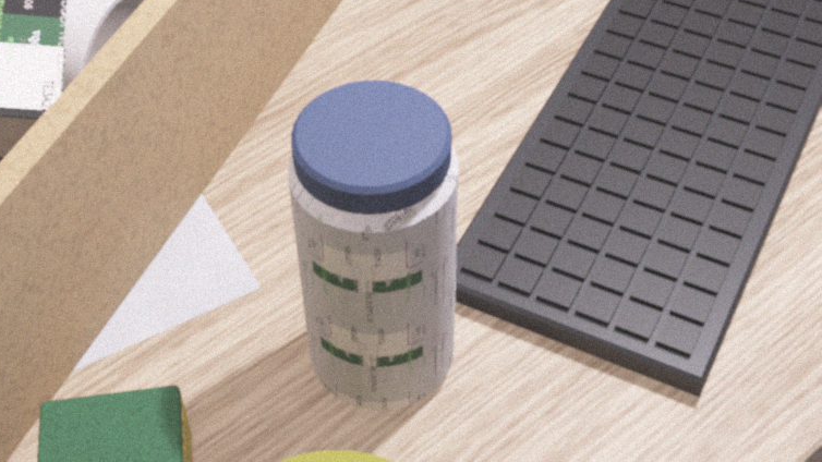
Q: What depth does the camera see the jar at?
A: approximately 46.2 centimetres
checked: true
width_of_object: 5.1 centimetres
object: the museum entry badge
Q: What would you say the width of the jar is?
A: approximately 6.3 centimetres
